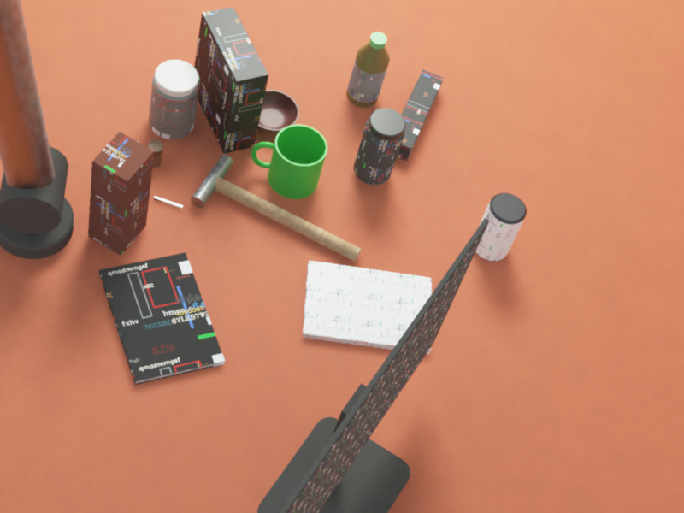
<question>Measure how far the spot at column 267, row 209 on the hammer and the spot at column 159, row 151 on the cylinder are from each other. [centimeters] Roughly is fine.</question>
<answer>~21 centimeters</answer>
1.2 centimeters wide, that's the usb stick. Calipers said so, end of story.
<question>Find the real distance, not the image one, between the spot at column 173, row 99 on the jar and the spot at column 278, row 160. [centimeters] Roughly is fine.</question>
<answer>~21 centimeters</answer>
